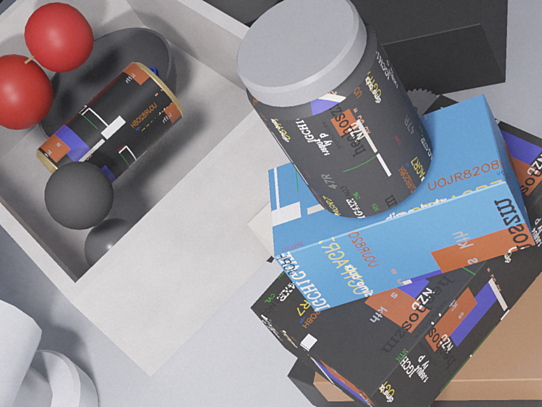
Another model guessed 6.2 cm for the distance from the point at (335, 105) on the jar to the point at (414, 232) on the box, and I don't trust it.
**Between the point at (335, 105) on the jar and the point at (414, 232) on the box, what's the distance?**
11.2 cm

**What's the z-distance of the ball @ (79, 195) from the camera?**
90 cm

